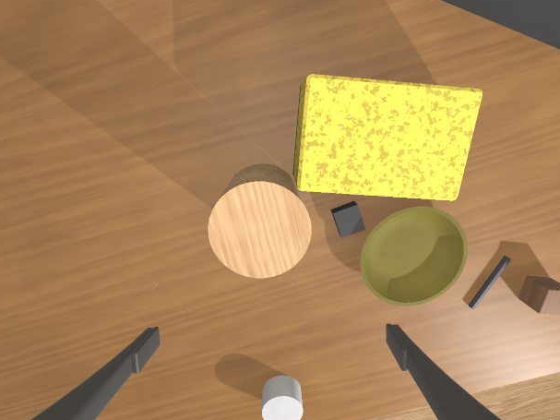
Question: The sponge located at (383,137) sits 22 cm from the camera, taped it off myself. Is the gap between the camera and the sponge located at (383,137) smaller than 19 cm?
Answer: Nope

